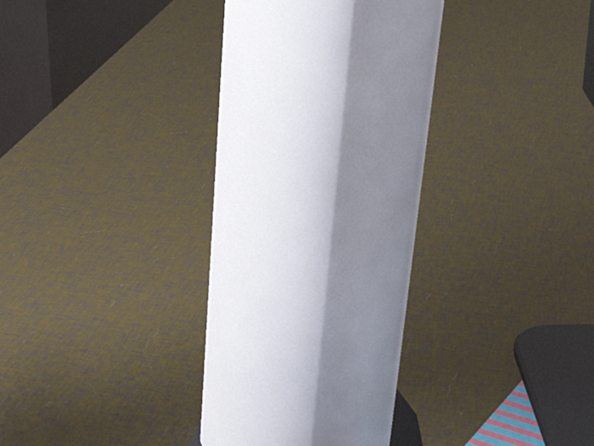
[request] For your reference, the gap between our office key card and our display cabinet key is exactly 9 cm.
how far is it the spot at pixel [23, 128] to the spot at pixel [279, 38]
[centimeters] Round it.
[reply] Roughly 118 cm.
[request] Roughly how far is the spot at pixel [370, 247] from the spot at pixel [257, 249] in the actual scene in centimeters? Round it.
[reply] Looks like 4 cm.
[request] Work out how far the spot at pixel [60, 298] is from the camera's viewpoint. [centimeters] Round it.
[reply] 102 cm from the camera.
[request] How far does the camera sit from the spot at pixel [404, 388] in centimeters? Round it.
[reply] 93 cm or so.
